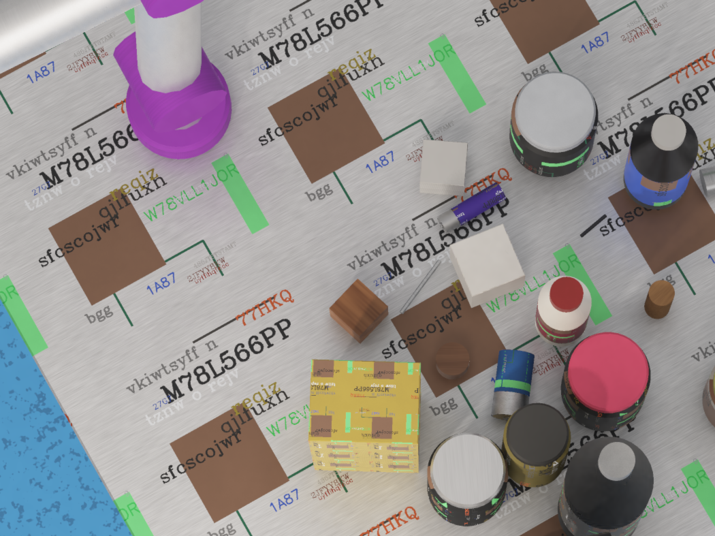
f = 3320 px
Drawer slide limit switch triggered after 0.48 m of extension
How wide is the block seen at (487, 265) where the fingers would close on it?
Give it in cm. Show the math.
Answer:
Distance from the camera ≈ 304.1 cm
Edge pixels: (458, 277), (515, 254)
Size in the image = √((515 - 458)² + (277 - 254)²) = 61 px
True size = distance from the camera × size in the image / focal length = 304.1 × 61 / 3320 = 5.6 cm
